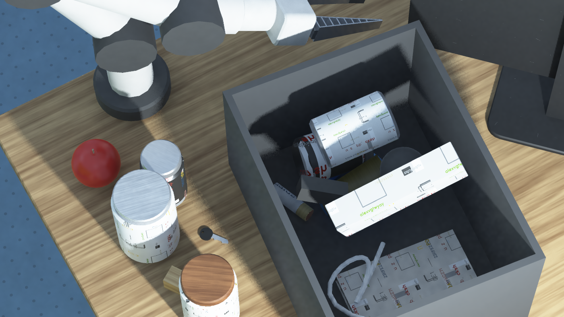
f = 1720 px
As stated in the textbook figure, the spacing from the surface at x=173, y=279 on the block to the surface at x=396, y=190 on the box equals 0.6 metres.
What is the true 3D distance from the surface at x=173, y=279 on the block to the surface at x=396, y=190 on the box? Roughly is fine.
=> 0.6 metres.
